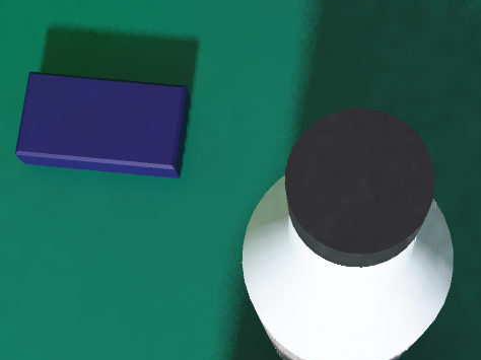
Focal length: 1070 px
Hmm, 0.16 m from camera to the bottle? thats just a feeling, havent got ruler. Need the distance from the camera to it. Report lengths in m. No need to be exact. I'd say 0.21 m.
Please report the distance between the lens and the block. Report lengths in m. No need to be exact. Close to 0.44 m.
